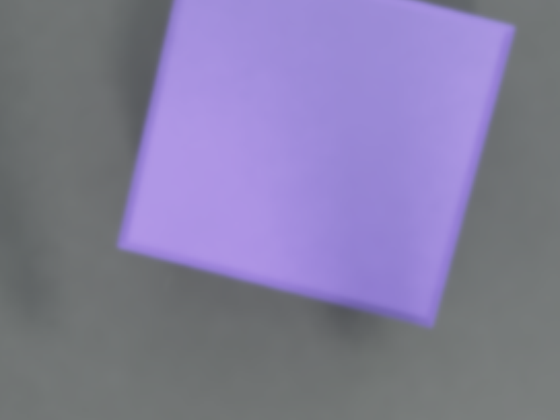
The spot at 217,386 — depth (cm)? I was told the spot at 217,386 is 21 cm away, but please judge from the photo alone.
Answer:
17.3 centimeters
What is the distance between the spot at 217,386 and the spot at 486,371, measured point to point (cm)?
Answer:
4.5 centimeters
